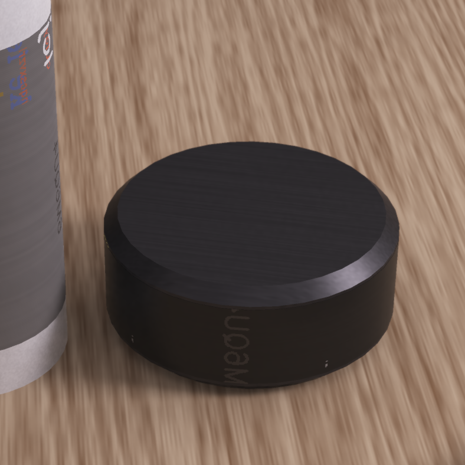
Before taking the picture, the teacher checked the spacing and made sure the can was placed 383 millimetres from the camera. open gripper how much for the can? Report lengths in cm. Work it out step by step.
Depth = 38.3 cm (as stated)
Edge pixels: (105, 265), (396, 265)
Apparent size = 396 - 105 = 291 px
Focal length ≈ 1680 px
True size = depth * apparent size / focal length = 38.3 * 291 / 1680 = 6.6 cm
